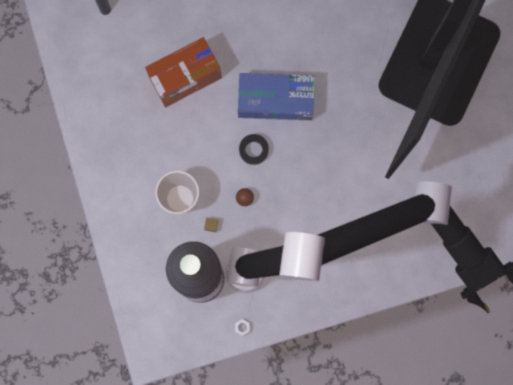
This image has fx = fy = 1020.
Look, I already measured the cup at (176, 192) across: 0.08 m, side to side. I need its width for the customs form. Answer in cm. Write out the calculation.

Physical size: about 8.0 cm, as given
Answer: 8.0 cm
